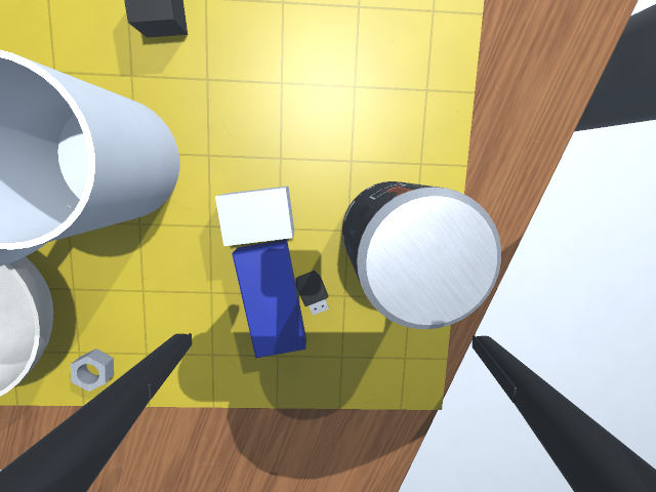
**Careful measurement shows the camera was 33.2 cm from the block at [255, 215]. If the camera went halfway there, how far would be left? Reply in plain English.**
Going by the figure you gave, it's 16.6 cm.

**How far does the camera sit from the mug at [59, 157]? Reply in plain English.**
35.1 cm.

